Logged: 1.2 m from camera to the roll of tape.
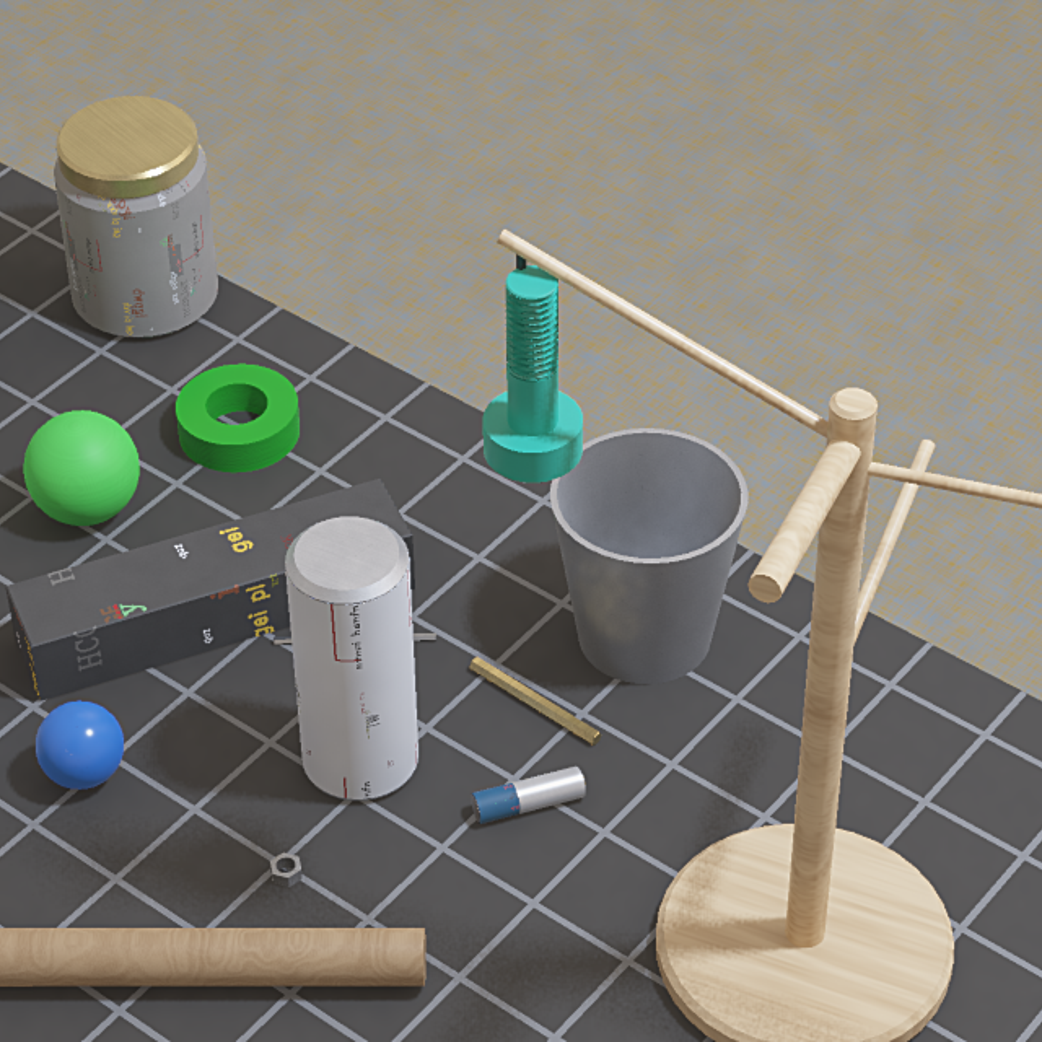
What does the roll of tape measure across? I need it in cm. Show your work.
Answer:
Depth = 120.0 cm (as stated)
Edge pixels: (176, 418), (298, 418)
Span in pixels = 298 − 176 = 122 px
Focal length ≈ 2980 px
Physical span = depth × span in pixels ÷ focal length = 120.0 × 122 ÷ 2980 = 4.9 cm
